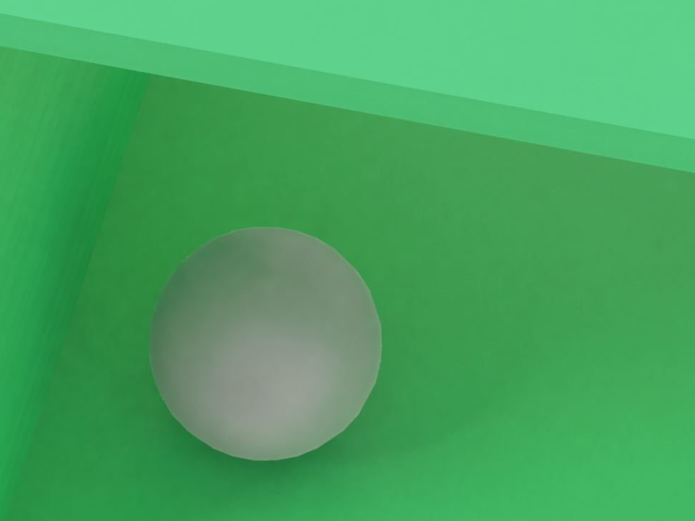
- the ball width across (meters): 0.042
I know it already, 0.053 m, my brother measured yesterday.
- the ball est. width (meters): 0.053
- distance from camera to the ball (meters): 0.727
